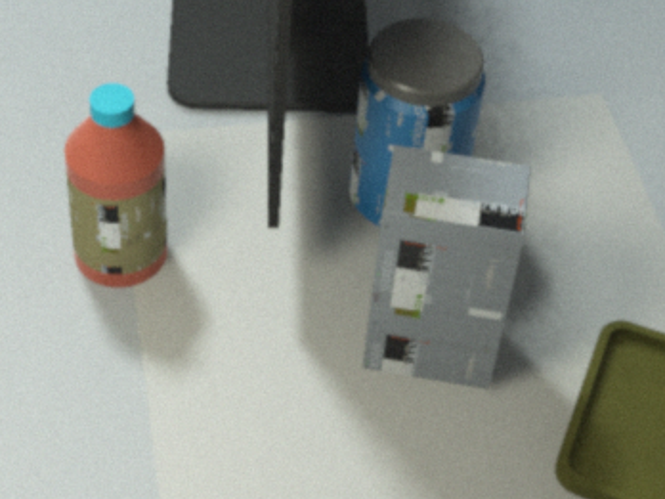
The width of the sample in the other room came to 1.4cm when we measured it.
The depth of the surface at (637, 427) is 103.8cm.
